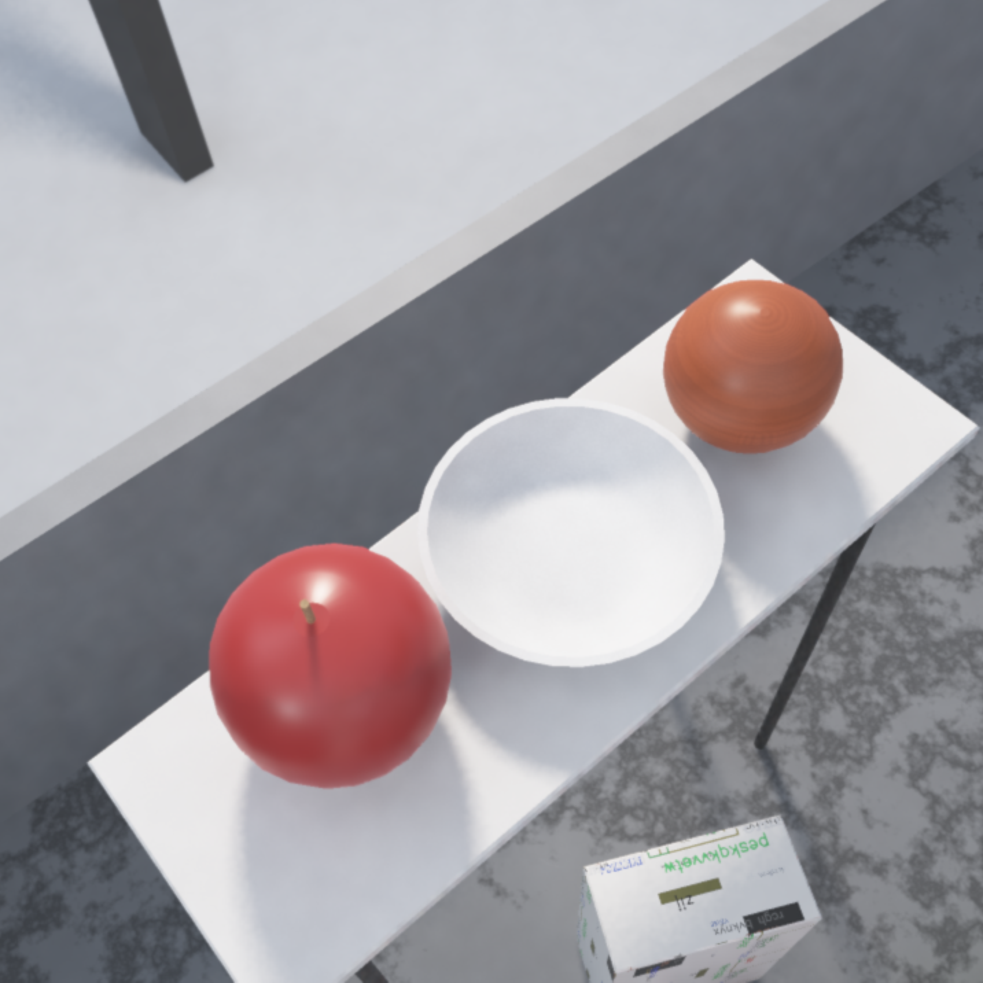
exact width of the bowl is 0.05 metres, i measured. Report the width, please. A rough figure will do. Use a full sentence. The physical width of the bowl comes out to 0.05 metres.
